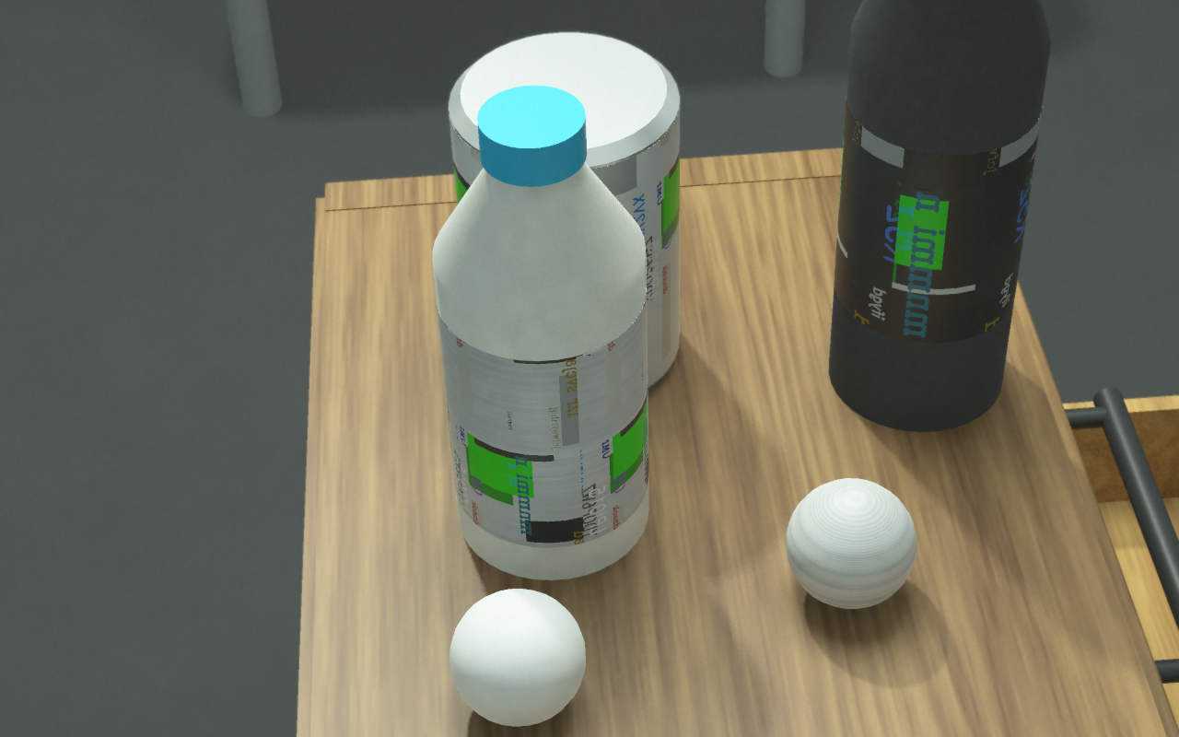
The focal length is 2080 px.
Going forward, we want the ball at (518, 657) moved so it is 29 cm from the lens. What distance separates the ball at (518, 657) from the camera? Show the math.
True span ≈ 3.9 cm
Opposite edges: (449, 657), (585, 657)
Span in pixels = 585 - 449 = 136 px
Depth = focal length · true span / span in pixels = 2080 · 3.9 / 136 = 59.6 cm
